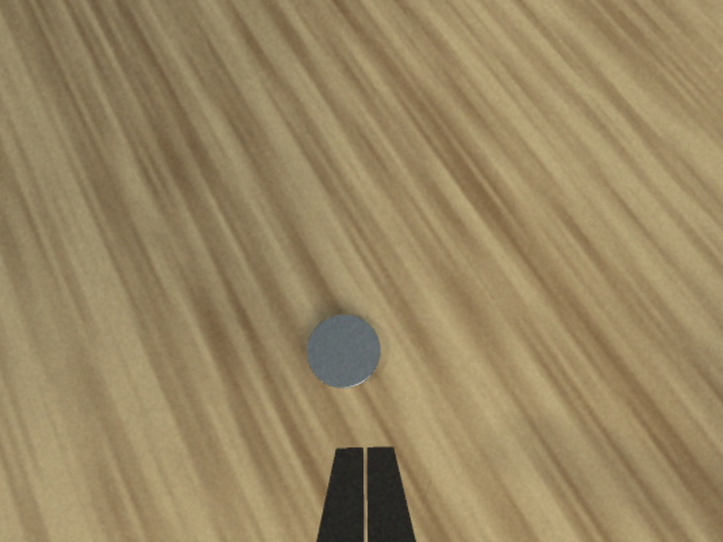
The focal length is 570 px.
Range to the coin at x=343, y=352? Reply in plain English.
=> In camera coordinates, the coin at x=343, y=352 has a depth of 14.9 cm.
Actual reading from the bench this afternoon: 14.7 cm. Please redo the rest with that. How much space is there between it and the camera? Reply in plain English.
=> Relative to the camera, the coin at x=343, y=352 sits at a depth of 14.7 cm.
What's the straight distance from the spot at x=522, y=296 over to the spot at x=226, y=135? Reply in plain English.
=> The 3D distance between the spot at x=522, y=296 and the spot at x=226, y=135 comes to 9.9 cm.
